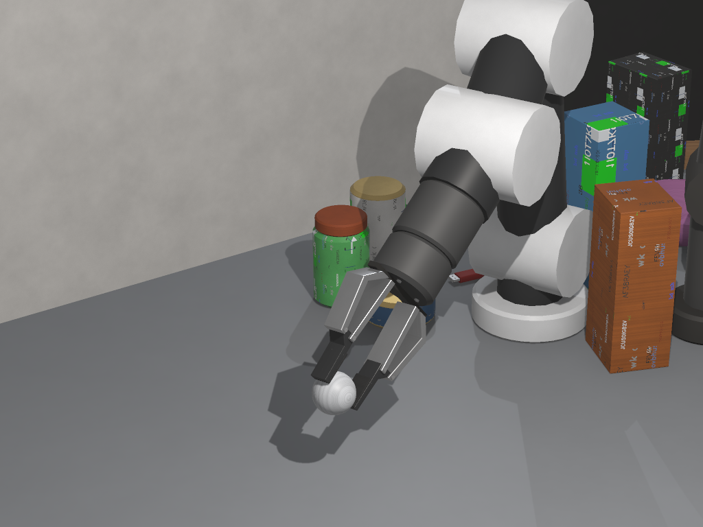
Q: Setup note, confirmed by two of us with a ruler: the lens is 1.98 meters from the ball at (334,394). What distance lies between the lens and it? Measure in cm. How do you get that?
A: Distance = 198.0 cm (given)
Answer: 198.0 cm
